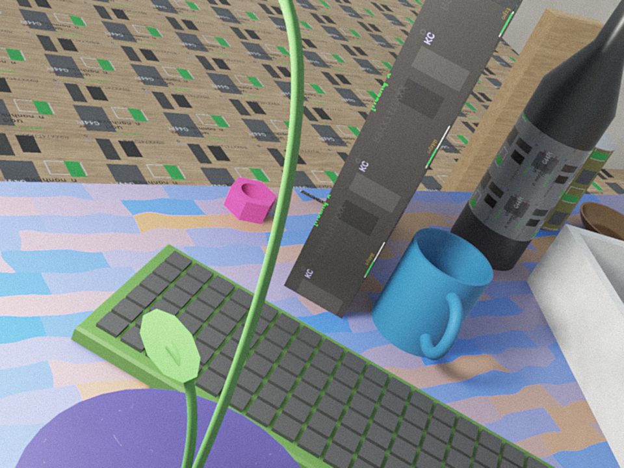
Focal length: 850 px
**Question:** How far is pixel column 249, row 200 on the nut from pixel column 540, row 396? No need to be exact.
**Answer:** approx. 30 centimeters

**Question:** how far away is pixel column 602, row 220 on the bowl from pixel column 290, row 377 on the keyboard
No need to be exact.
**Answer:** approx. 62 centimeters

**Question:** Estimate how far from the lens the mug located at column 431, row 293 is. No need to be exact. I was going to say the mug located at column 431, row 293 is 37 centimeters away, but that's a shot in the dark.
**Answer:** approx. 66 centimeters

